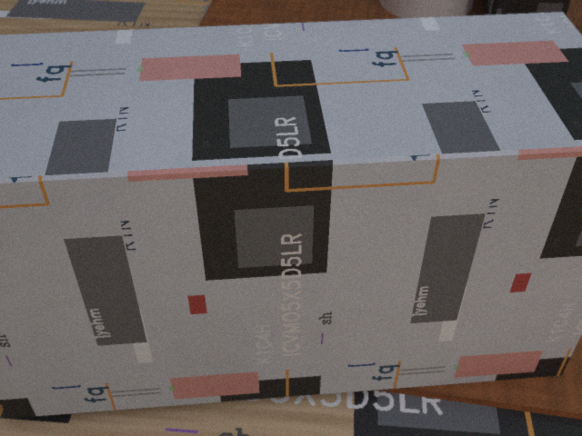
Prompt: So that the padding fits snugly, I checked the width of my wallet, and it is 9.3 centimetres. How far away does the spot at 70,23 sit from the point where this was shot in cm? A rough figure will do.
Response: 39 centimetres.

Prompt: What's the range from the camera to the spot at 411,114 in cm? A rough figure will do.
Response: 16 centimetres.

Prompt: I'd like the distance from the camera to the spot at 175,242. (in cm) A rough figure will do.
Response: 16 centimetres.

